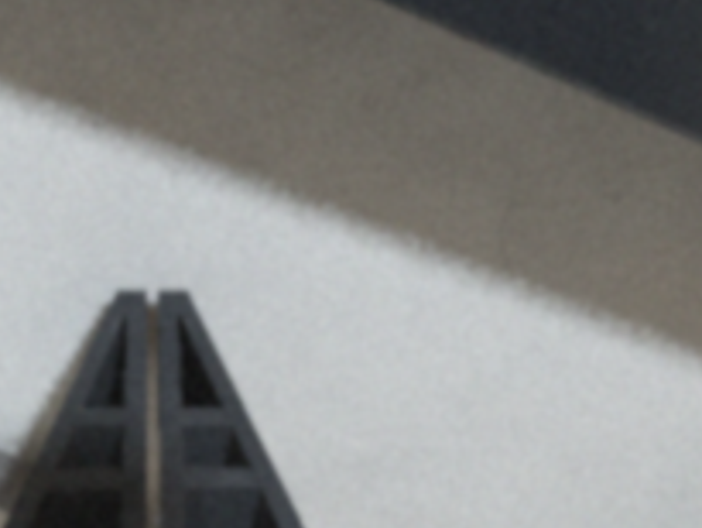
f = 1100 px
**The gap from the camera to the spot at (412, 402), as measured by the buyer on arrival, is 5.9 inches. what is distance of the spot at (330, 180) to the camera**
4.9 inches

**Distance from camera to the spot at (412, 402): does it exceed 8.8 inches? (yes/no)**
no

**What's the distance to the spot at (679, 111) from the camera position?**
3.7 inches

